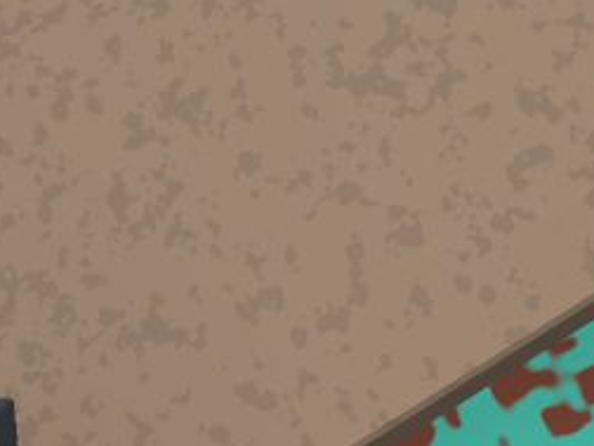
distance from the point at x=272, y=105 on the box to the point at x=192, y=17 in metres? 0.019 meters
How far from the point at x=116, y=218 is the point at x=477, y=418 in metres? 0.061 meters
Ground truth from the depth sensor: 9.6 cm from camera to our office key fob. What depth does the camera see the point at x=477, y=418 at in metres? 0.137 meters
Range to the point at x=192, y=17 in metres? 0.133 meters
